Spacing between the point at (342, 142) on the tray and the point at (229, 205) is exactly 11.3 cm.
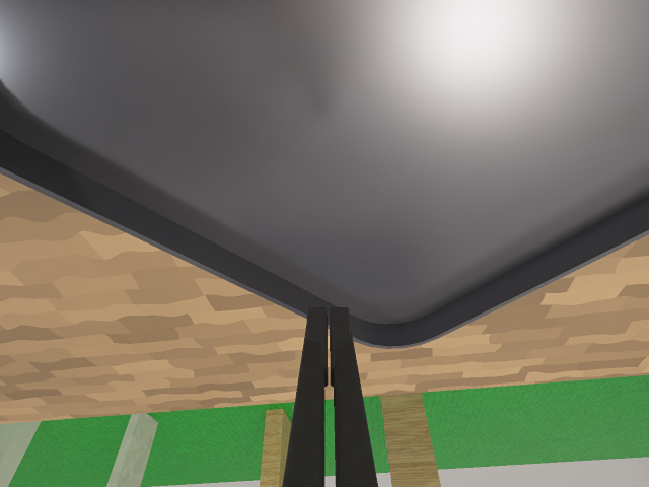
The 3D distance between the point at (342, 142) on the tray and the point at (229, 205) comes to 11.3 cm.
